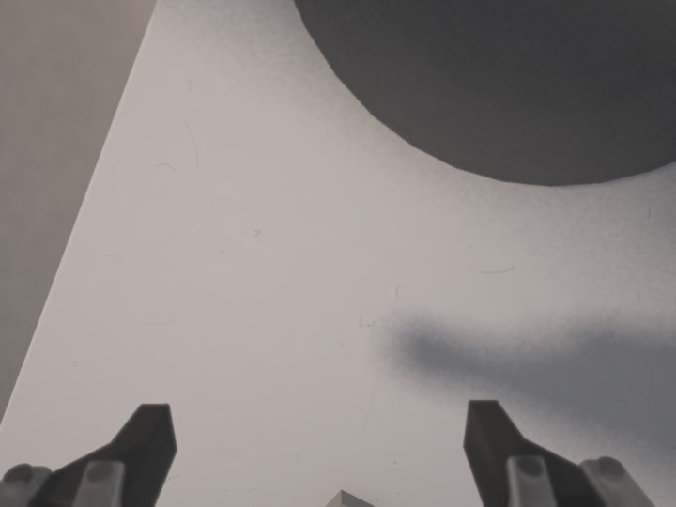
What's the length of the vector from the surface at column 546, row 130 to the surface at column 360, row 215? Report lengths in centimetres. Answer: 7.8 centimeters
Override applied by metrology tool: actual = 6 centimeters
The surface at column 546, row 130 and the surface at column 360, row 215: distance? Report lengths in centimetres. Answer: 6 centimeters
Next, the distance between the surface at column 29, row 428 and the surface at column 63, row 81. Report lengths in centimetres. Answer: 81.3 centimeters
